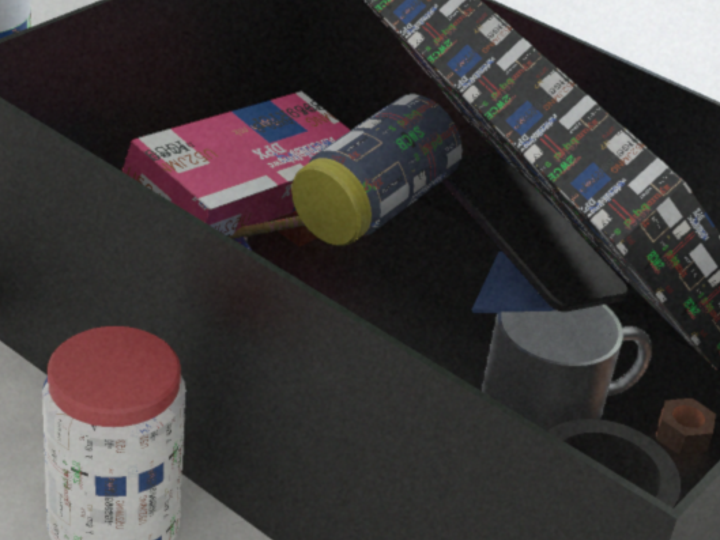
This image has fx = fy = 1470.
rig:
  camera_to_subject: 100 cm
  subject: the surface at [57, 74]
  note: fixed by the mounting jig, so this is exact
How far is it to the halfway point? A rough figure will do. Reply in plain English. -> Going by the figure you gave, it's 50 cm.
